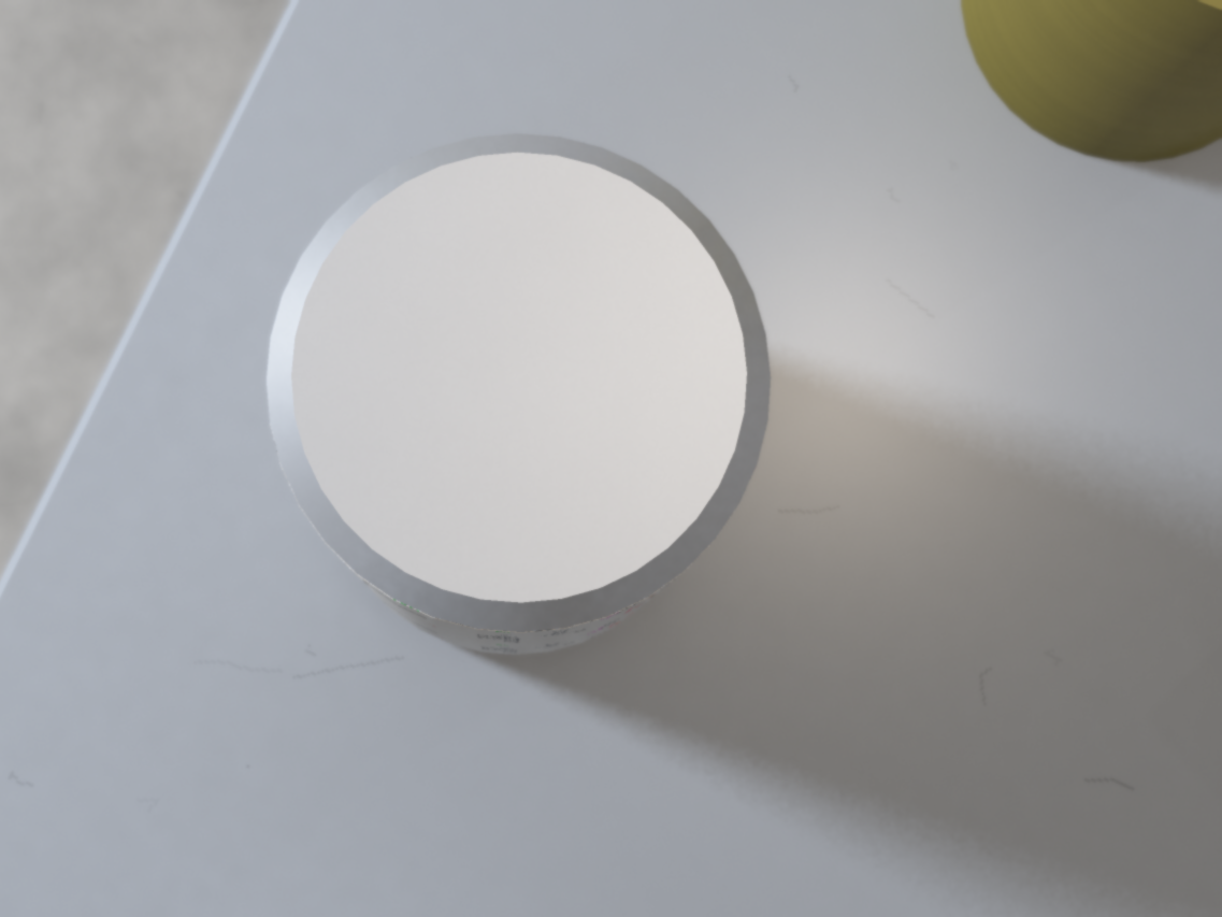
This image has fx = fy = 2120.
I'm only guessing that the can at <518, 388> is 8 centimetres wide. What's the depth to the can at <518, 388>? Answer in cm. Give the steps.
Actual size ≈ 7.3 cm
Endpoints: (341, 206), (695, 559)
Apparent size = √((695 - 341)² + (559 - 206)²) = 500 px
Distance from the camera = focal length × actual size / apparent size = 2120 × 7.3 / 500 = 31.0 cm
